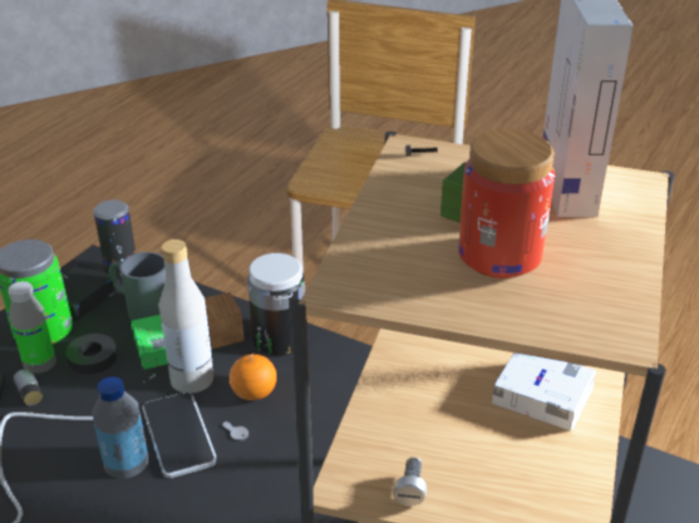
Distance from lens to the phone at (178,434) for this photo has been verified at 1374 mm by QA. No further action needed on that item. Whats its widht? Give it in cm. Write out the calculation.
Depth ≈ 137.4 cm (as stated)
Opposite edges: (154, 442), (204, 426)
Size in the image = √((204 - 154)² + (442 - 426)²) = 52 px
Focal length ≈ 970 px
True size = depth · size in the image / focal length = 137.4 · 52 / 970 = 7.4 cm
